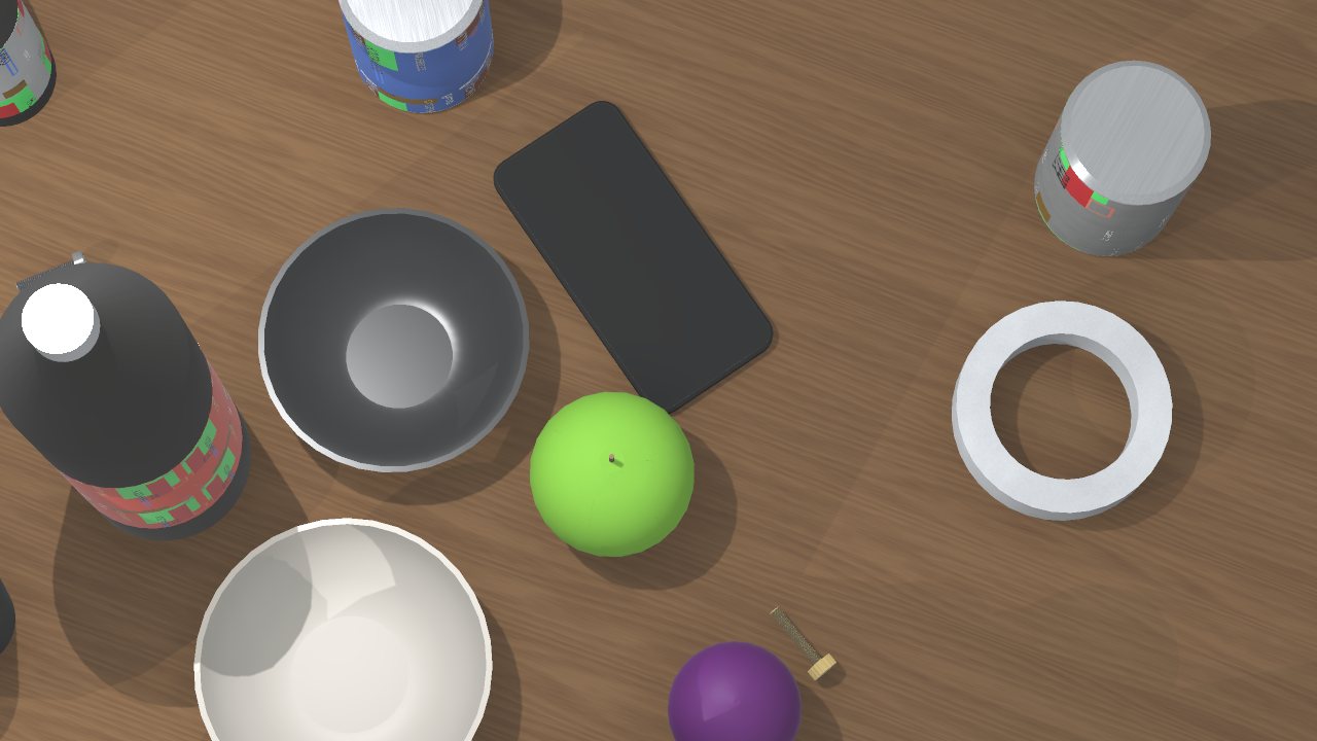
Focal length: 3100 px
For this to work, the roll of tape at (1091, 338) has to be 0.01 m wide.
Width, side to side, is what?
0.11 m
